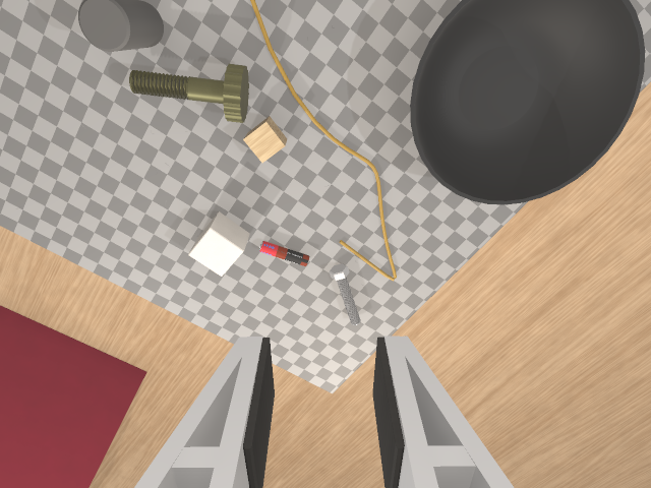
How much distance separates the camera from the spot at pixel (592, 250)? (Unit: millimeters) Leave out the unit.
1154
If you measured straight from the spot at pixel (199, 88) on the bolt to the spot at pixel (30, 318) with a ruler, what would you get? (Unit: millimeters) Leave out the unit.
1311
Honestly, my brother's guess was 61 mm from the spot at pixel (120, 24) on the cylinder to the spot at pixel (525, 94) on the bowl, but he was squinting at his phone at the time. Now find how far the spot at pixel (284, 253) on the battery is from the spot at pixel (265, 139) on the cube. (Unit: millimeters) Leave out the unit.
104
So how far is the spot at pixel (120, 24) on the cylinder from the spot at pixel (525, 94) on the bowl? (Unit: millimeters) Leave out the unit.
276
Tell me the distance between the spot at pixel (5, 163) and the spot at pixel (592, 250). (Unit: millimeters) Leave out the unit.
1311
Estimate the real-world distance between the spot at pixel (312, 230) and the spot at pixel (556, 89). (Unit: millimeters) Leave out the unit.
217
